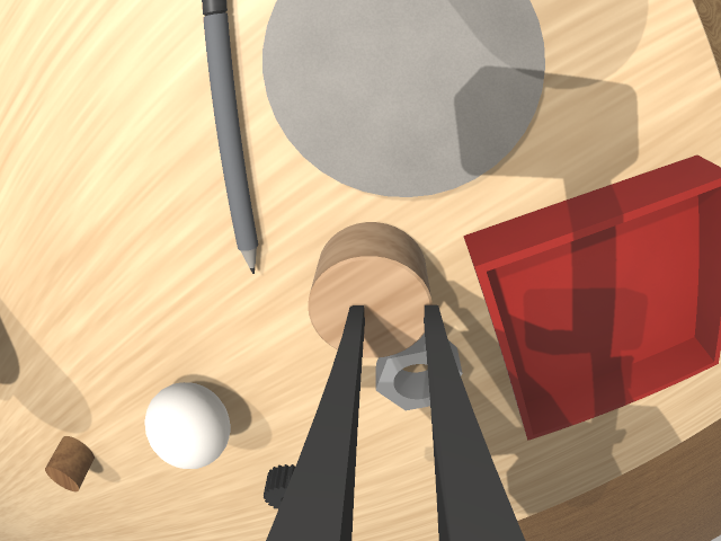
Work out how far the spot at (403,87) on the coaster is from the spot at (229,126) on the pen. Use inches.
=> 2.3 inches
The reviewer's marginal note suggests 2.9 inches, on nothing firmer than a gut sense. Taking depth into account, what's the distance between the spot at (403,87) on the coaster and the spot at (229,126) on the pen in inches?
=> 2.3 inches
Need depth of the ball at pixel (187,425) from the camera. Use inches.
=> 6.9 inches
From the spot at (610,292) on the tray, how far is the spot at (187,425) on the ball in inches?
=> 7.6 inches
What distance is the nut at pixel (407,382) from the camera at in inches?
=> 7.4 inches
